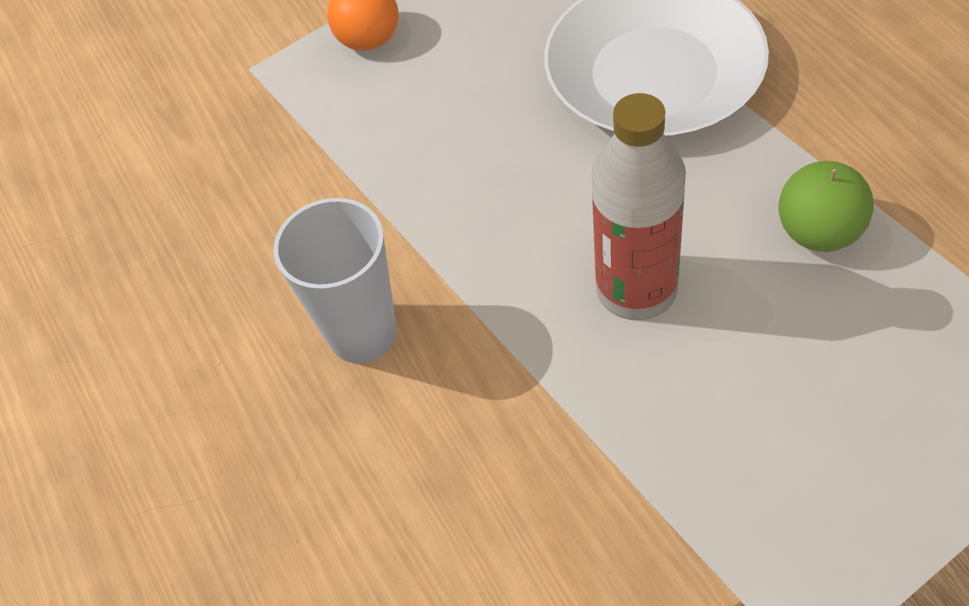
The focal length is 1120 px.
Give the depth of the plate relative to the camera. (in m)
~0.915m
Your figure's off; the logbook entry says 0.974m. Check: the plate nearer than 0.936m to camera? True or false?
False
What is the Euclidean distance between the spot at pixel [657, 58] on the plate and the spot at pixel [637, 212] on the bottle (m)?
~0.296m
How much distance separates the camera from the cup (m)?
~0.82m
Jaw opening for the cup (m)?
~0.067m
